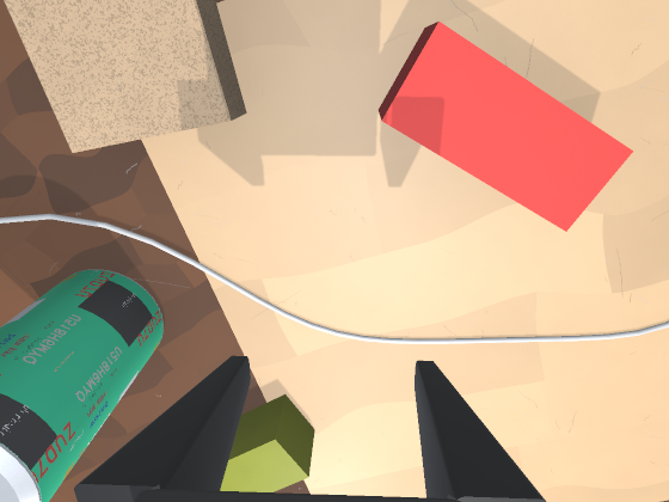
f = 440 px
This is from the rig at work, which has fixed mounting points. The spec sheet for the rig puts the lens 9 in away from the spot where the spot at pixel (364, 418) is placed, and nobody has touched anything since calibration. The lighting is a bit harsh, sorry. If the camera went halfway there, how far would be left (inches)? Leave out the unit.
4.5
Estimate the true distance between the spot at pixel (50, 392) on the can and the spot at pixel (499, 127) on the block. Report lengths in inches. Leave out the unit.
6.4
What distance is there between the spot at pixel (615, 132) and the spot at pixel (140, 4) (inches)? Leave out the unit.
6.7
